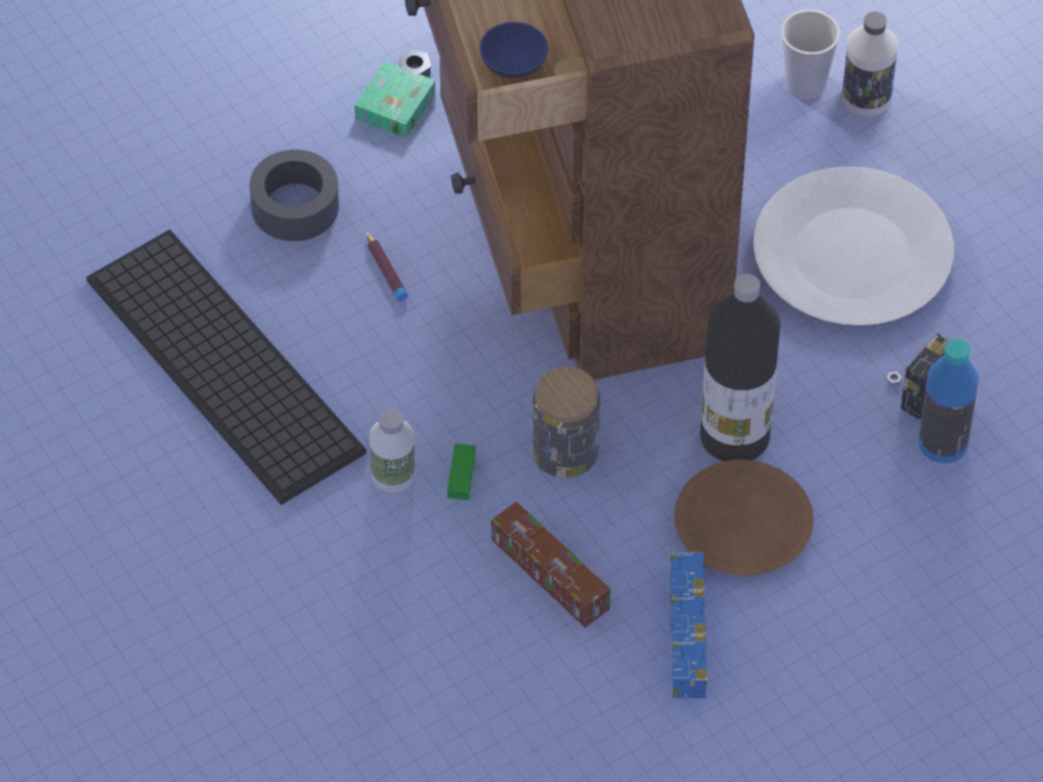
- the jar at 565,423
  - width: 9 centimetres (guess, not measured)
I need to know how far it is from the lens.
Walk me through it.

Actual size: about 8.1 cm
Edges: (533, 422), (599, 422)
Size in the image = 599 - 533 = 66 px
Focal length: about 4130 px
Depth = focal length * actual size / size in the image = 4130 * 8.1 / 66 = 506.9 cm
